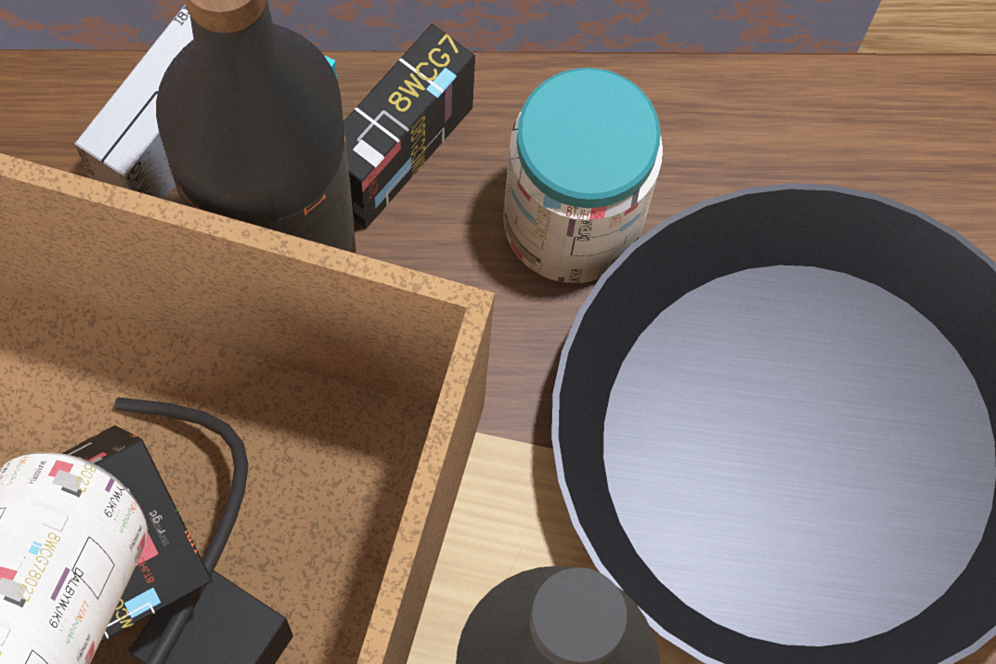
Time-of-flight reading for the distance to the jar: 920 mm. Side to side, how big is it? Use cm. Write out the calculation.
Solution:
Depth = 92.0 cm (from the question)
Edges: (508, 168), (655, 182)
Apparent size = √((655 − 508)² + (182 − 168)²) = 148 px
Focal length ≈ 2040 px
Real size = depth × apparent size / focal length = 92.0 × 148 / 2040 = 6.7 cm
